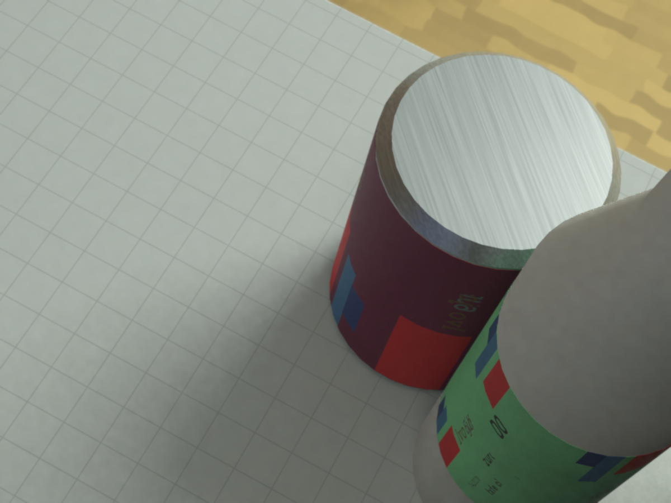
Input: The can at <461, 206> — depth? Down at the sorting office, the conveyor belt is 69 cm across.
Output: Somewhere near 33.6 cm.
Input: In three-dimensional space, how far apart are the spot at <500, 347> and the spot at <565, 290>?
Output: roughly 3.7 cm
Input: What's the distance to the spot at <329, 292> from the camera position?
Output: I'd estimate 43.6 cm.
